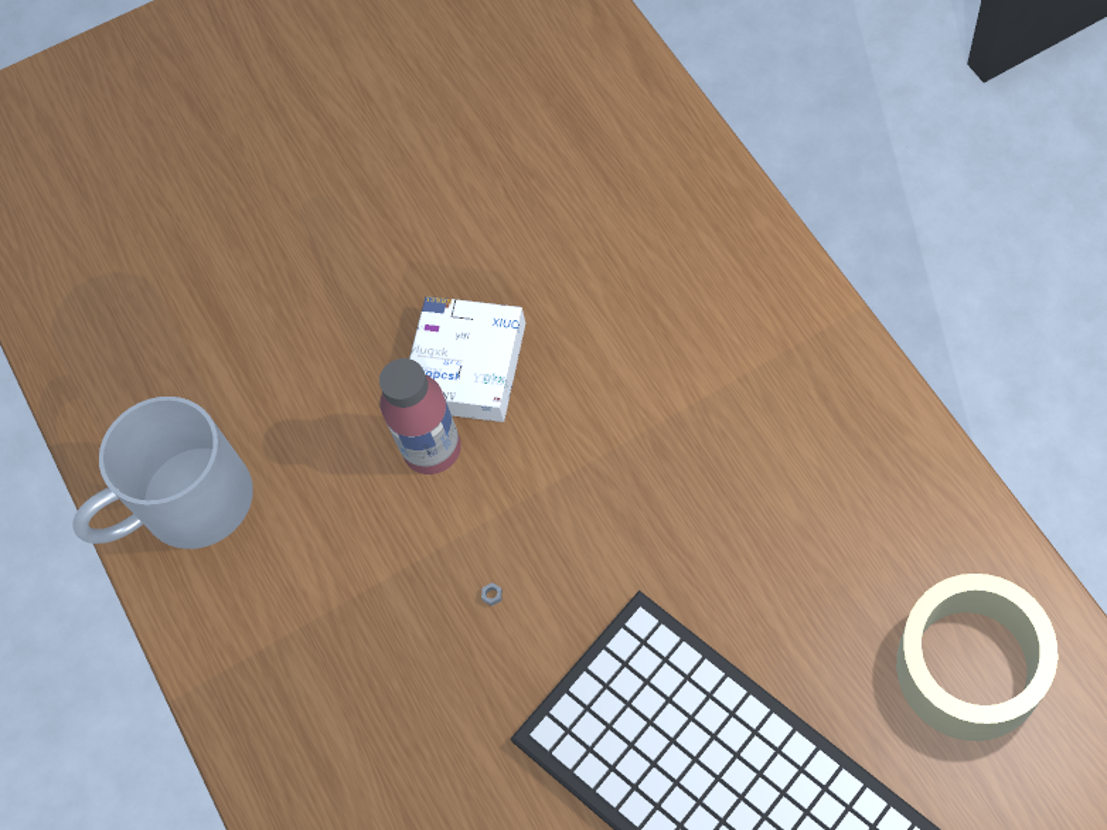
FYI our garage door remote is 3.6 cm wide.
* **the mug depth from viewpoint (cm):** 109
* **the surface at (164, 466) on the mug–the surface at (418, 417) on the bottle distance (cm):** 21
